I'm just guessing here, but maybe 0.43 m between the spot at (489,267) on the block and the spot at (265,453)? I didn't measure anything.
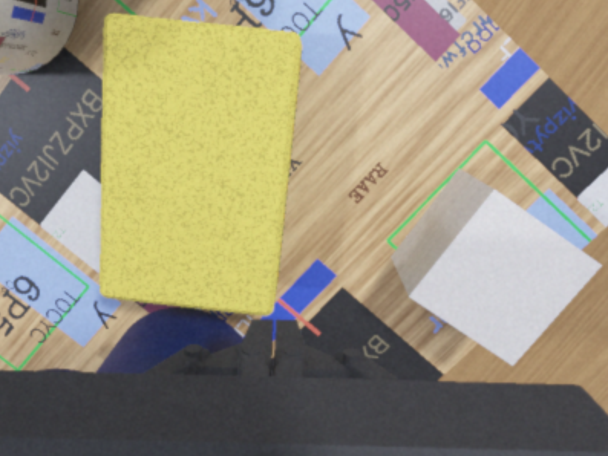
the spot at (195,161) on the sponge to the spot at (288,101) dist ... 0.041 m
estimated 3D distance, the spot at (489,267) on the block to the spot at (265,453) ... 0.149 m
